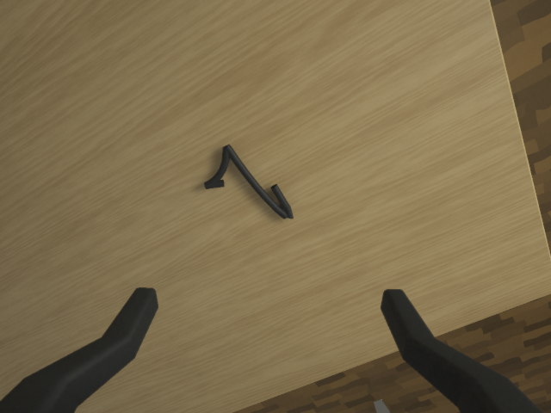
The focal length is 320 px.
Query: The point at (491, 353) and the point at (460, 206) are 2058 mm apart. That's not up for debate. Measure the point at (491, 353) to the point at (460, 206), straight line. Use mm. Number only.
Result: 2058
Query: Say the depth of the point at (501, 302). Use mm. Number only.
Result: 364
